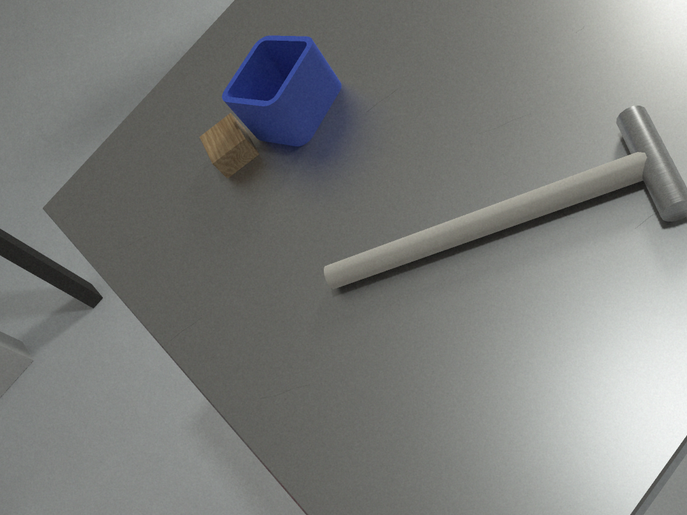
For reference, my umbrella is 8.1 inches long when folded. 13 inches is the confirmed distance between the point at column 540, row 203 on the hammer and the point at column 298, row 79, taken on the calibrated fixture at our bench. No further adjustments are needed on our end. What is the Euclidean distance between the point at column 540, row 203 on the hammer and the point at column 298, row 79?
13 inches

